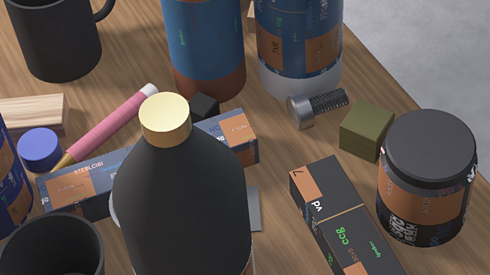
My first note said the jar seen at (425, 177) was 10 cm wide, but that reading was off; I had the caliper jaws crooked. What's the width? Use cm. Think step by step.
Depth ~ 77.9 cm
Edges: (378, 173), (473, 182)
Size in the image = sqrt((473 - 378)**2 + (182 - 173)**2) = 95 px
Focal length ~ 910 px
True size = depth * size in the image / focal length = 77.9 * 95 / 910 = 8.1 cm
